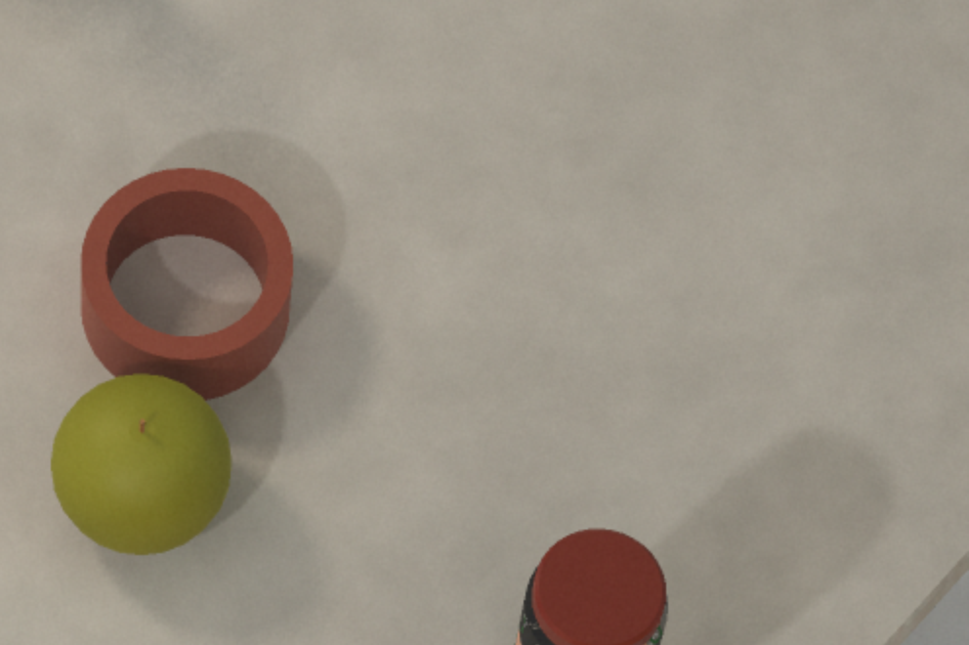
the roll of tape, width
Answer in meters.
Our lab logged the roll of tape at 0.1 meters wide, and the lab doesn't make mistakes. 0.1 meters.
